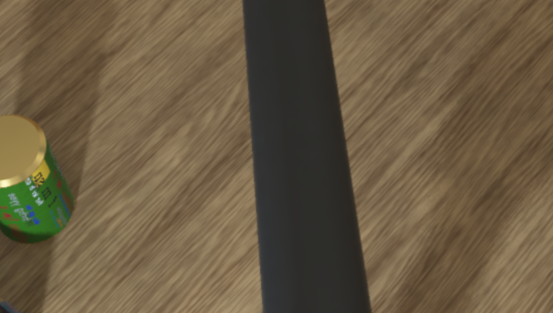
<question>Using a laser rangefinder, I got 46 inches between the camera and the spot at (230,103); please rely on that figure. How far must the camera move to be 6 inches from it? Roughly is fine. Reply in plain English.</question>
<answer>That would be 40 inches.</answer>
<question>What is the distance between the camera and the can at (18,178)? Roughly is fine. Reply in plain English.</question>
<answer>In camera coordinates, the can at (18,178) has a depth of 39 inches.</answer>
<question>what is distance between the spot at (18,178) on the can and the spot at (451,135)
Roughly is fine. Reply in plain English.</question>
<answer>The spot at (18,178) on the can and the spot at (451,135) are 18 inches apart.</answer>
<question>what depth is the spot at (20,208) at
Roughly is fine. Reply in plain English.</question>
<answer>Measured from the camera, the spot at (20,208) is 40 inches away.</answer>
